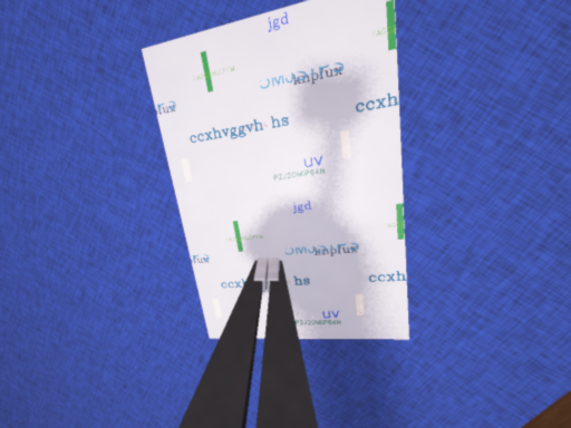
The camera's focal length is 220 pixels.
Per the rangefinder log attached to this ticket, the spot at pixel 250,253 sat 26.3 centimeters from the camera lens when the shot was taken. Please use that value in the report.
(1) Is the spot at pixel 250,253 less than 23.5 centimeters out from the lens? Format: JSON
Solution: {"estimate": false}
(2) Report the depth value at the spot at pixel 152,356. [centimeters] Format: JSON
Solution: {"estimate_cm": 32.5}
